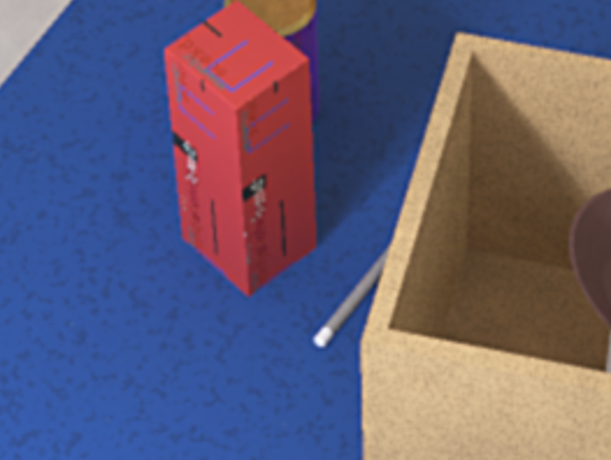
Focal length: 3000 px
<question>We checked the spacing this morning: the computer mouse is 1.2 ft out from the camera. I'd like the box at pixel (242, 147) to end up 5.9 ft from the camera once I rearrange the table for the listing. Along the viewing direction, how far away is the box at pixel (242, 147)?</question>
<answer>6.6 ft</answer>
